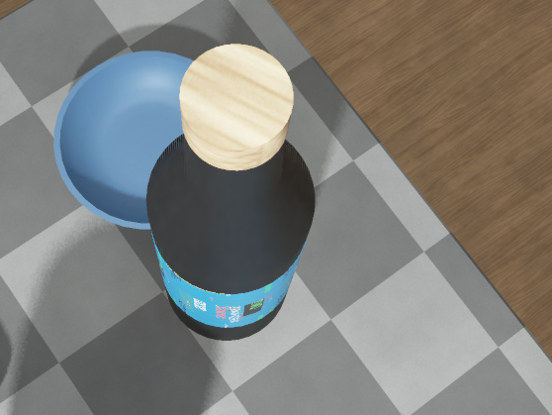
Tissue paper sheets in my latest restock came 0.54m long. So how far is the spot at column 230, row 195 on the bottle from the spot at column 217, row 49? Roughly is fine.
About 0.05m.
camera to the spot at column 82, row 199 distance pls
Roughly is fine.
About 0.46m.
